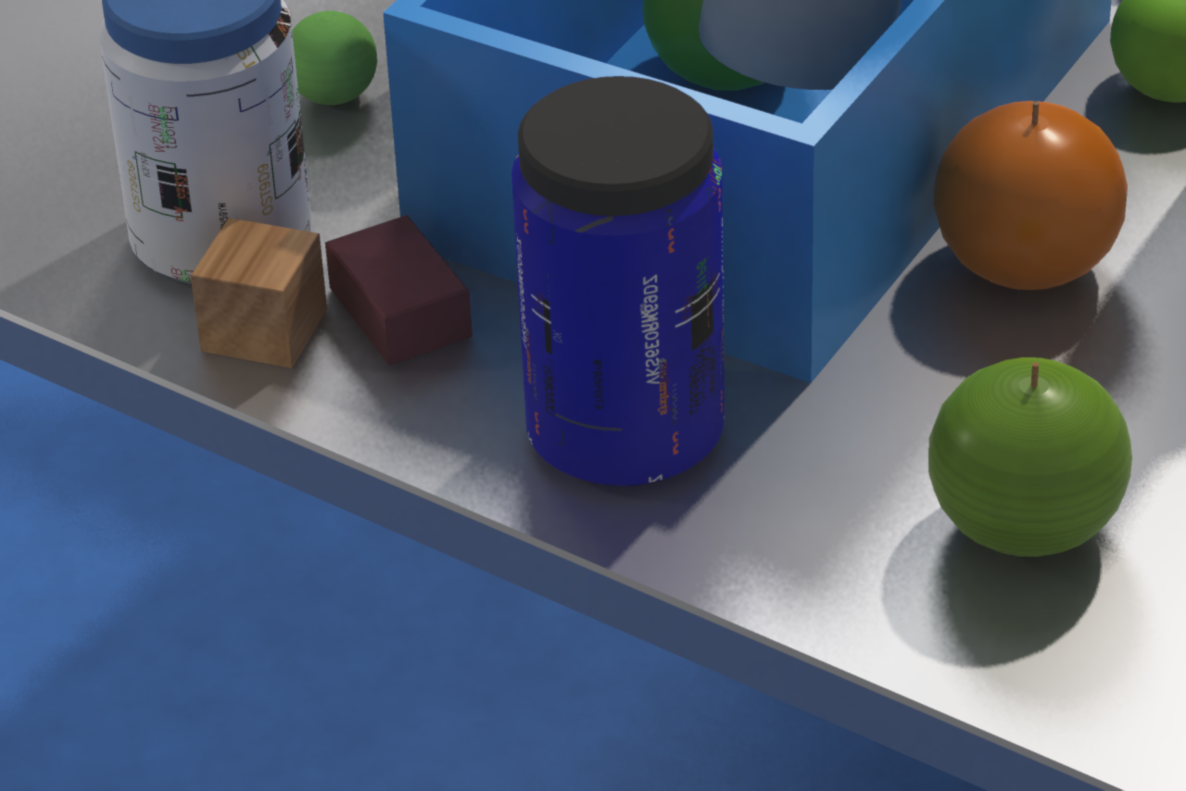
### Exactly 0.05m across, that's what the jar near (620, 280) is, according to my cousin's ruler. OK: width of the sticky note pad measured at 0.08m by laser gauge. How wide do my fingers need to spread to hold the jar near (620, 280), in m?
0.05m

